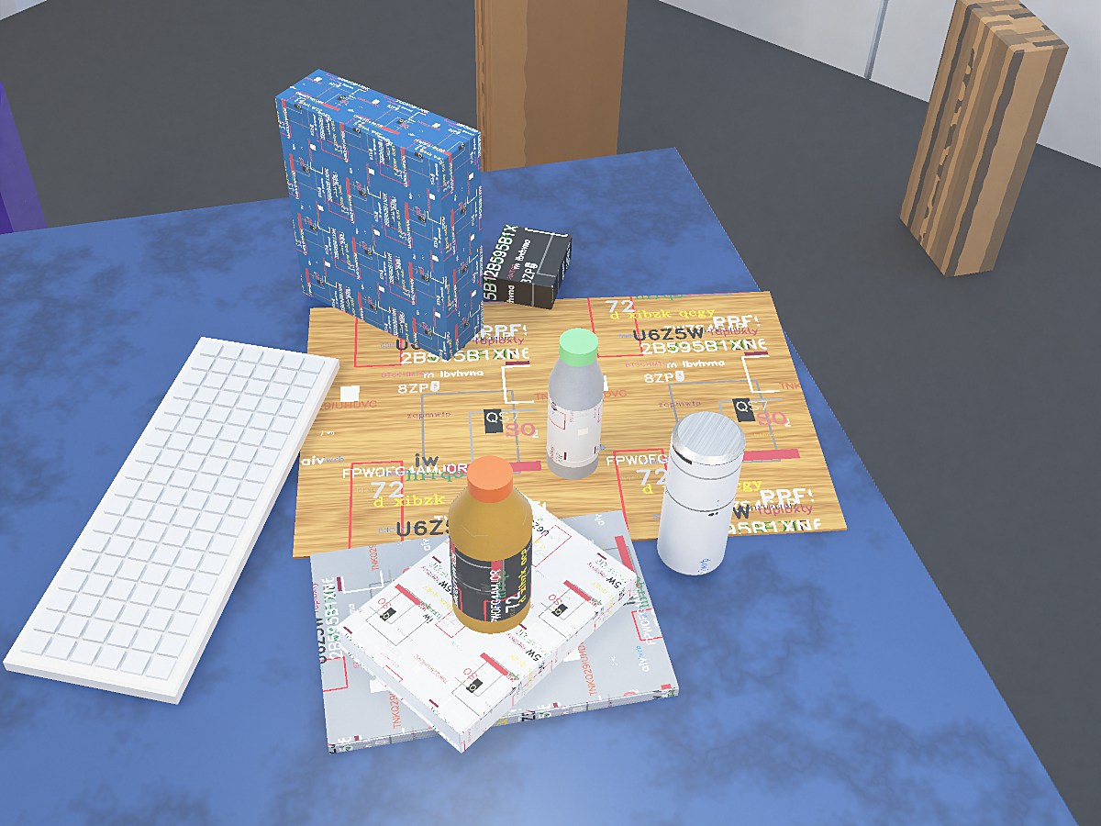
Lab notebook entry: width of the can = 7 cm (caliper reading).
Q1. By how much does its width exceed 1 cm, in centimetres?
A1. 6 cm

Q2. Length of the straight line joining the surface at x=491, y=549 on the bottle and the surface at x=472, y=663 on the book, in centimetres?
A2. 14 cm

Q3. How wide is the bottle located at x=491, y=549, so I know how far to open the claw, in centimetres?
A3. 7 cm

